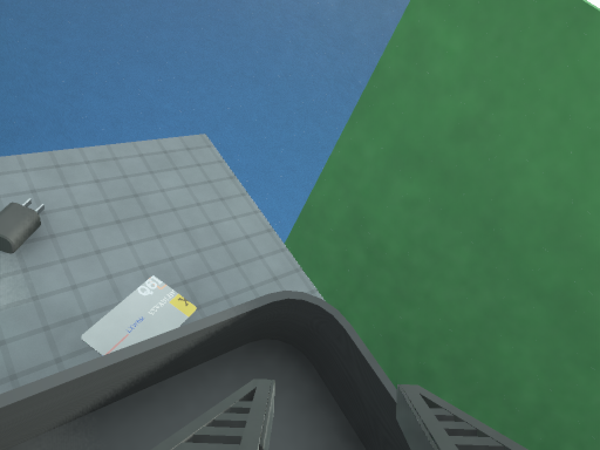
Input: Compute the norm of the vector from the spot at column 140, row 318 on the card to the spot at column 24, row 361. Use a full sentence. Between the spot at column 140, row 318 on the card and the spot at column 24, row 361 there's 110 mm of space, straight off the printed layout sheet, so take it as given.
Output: From the spot at column 140, row 318 on the card to the spot at column 24, row 361 it is 110 mm.
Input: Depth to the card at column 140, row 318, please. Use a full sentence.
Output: The card at column 140, row 318 is at a depth of 476 mm.
